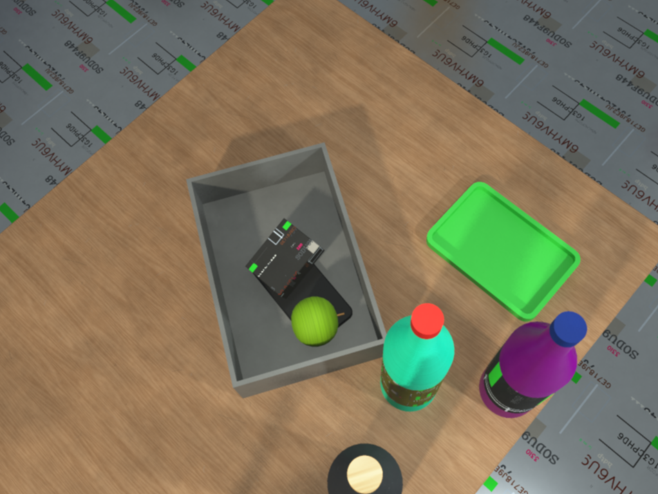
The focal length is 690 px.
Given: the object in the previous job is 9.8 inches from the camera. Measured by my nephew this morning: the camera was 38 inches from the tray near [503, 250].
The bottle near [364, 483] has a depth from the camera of 22.9 inches.
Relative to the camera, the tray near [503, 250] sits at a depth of 38 inches.
